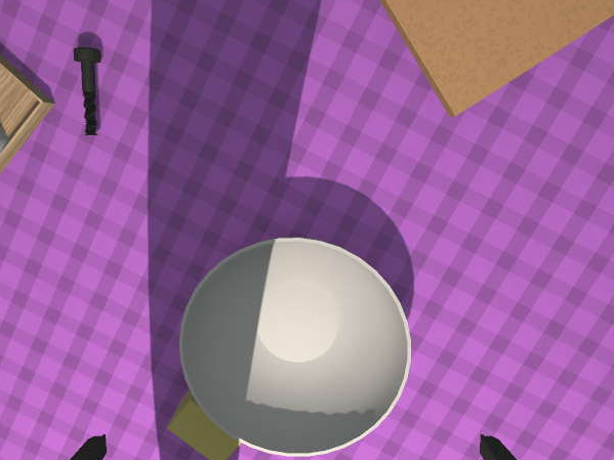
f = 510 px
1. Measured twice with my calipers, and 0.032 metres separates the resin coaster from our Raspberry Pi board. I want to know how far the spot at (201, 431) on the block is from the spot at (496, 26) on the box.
Close to 0.438 metres.
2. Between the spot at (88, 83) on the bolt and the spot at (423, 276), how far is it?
Around 0.355 metres, point to point.
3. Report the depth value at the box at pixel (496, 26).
I'd say 0.424 metres.
